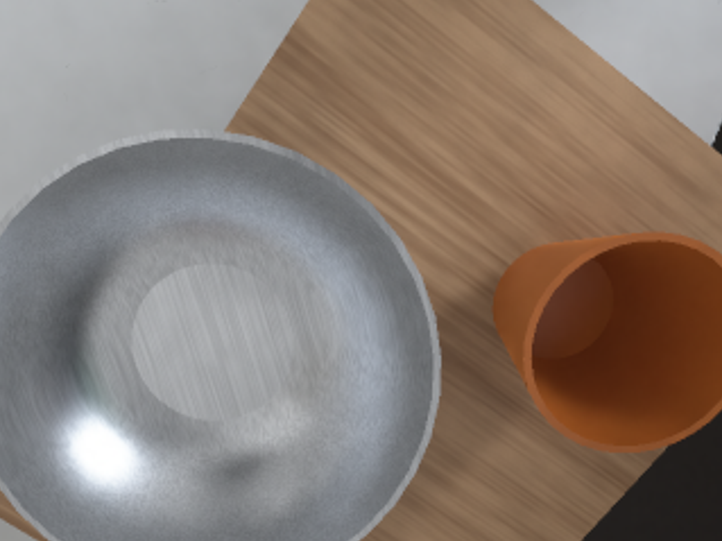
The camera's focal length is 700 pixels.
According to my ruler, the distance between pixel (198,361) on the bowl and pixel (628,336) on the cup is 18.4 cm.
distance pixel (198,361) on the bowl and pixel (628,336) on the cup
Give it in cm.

18.4 centimetres

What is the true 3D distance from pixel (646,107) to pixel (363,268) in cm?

13.6 centimetres

